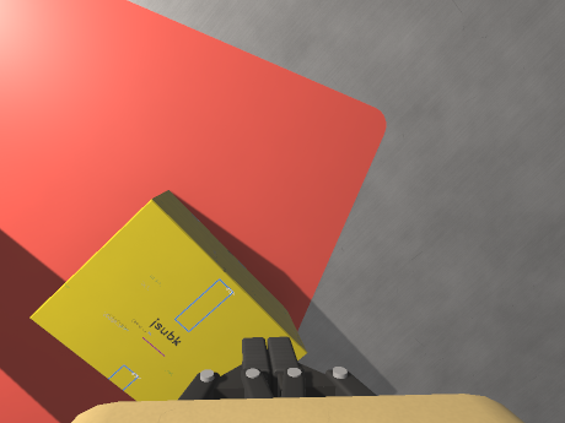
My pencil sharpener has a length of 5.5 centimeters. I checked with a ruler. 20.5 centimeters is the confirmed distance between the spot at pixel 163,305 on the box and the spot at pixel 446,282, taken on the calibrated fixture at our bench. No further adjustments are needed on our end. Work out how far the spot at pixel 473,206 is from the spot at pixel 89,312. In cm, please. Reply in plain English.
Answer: Between the spot at pixel 473,206 and the spot at pixel 89,312, the distance is 25.5 centimeters.
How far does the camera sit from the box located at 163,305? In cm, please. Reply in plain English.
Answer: Relative to the camera, the box located at 163,305 sits at a depth of 14.7 centimeters.
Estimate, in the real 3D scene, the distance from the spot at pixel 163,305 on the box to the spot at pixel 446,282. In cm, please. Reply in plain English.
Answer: The vector from the spot at pixel 163,305 on the box to the spot at pixel 446,282 has a length of 20.5 centimeters.
